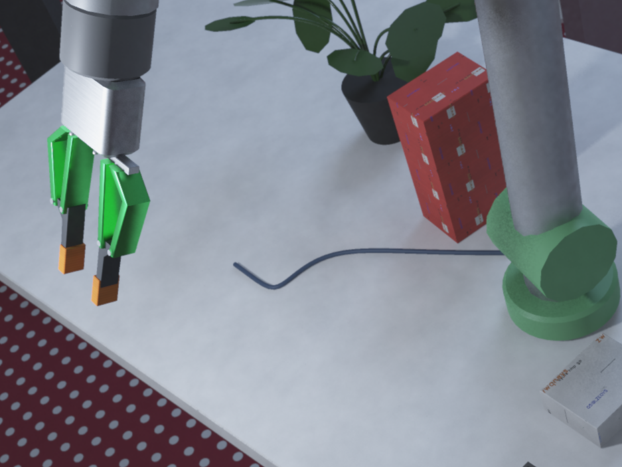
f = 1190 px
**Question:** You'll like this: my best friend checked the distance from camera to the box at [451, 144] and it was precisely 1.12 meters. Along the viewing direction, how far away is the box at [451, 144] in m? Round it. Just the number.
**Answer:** 1.12

